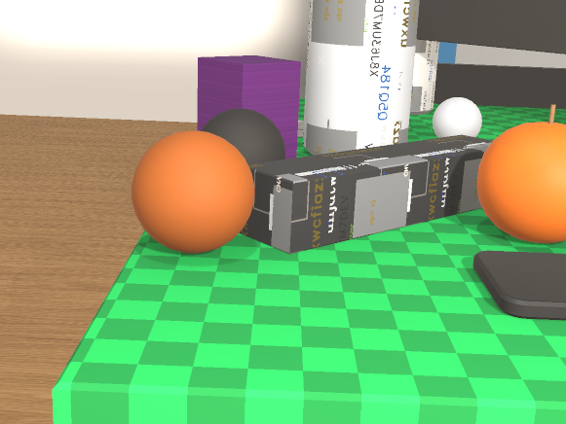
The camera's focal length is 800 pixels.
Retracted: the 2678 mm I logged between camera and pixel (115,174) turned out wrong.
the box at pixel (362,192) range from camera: 433 mm.
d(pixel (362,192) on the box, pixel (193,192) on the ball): 105 mm.
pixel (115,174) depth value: 3567 mm.
